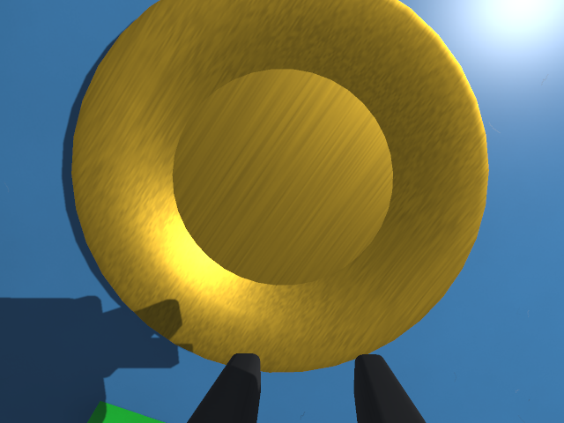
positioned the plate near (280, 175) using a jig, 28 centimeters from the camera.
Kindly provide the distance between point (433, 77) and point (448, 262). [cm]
10.2 cm
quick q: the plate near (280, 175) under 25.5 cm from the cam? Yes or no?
No
